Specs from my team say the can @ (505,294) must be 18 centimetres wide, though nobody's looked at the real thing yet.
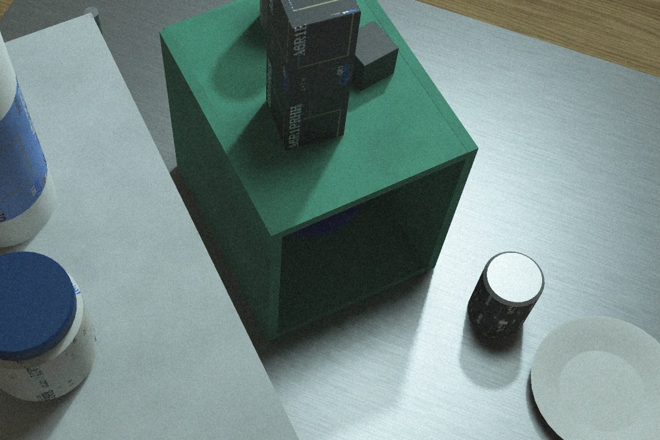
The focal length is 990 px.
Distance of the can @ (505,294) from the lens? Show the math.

Actual span ≈ 7.0 cm
Edge pixels: (478, 281), (531, 308)
Span in the image = sqrt((531 - 478)^2 + (308 - 281)^2) = 59 px
Distance = focal length * actual span / span in the image = 990 * 7.0 / 59 = 117.5 cm
